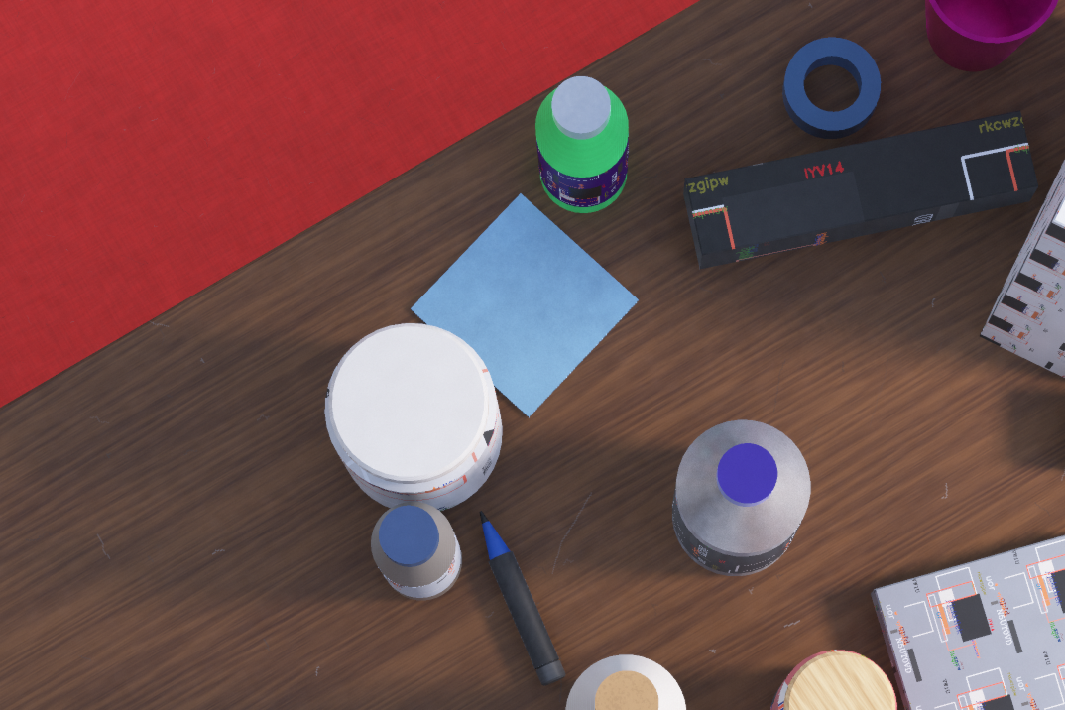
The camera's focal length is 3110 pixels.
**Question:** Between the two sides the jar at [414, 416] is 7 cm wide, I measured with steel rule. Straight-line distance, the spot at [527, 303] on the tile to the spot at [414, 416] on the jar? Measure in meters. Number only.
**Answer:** 0.12

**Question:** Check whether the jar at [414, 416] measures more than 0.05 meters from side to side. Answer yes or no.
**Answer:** Yes.

